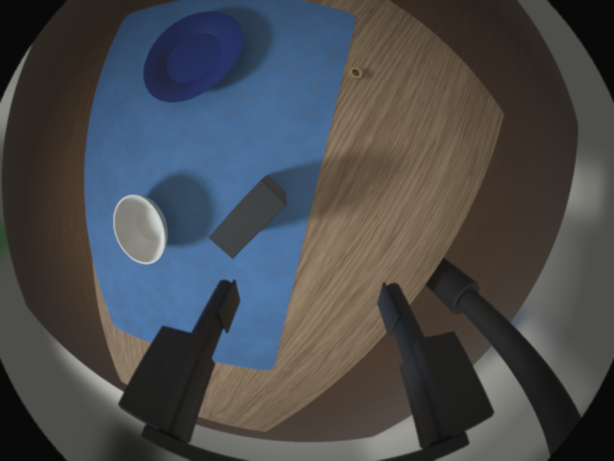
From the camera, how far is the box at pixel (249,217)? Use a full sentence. The camera is separated from the box at pixel (249,217) by 18.9 cm.
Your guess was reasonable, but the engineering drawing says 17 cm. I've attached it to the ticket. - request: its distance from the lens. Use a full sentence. The box at pixel (249,217) is at a depth of 17 cm.
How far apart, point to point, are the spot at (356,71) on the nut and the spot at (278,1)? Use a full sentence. Going straight from the spot at (356,71) on the nut to the spot at (278,1) covers 14.7 cm.
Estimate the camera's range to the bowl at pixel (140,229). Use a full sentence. Along the camera's viewing axis, the bowl at pixel (140,229) is 21.9 cm out.
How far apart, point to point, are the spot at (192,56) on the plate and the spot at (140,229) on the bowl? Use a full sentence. The Euclidean distance from the spot at (192,56) on the plate to the spot at (140,229) on the bowl measures 23.3 cm.
